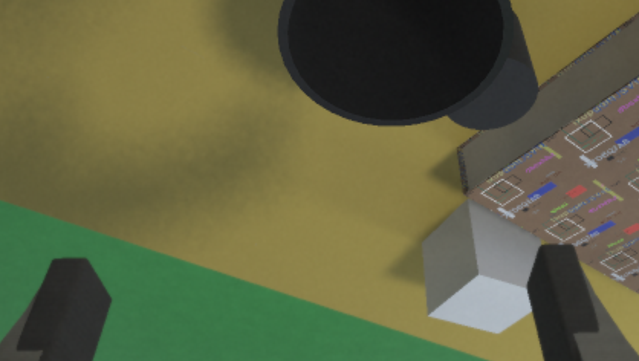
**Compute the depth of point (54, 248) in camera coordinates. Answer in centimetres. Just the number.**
192.1

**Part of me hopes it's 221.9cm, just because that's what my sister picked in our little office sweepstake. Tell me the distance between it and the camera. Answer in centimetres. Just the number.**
192.1

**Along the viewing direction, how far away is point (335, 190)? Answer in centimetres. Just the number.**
35.1

